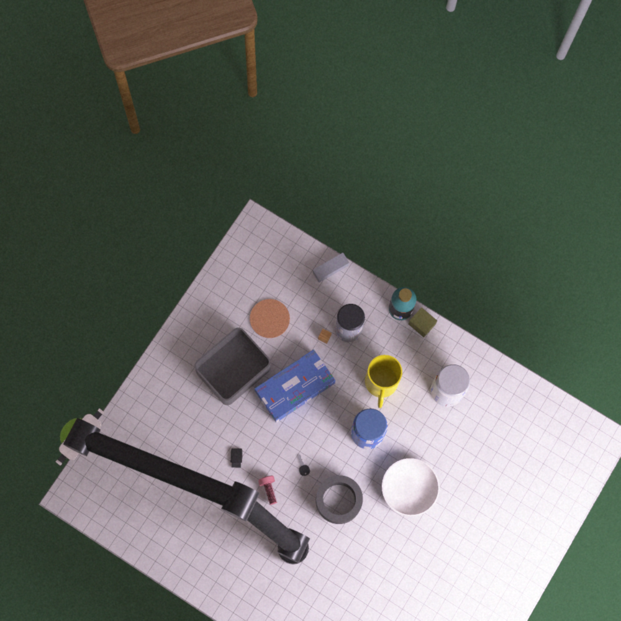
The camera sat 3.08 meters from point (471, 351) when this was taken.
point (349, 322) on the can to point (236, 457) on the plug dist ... 0.42 meters
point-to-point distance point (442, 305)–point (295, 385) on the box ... 0.89 meters
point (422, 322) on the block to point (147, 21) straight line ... 1.17 meters
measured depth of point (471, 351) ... 3.08 meters
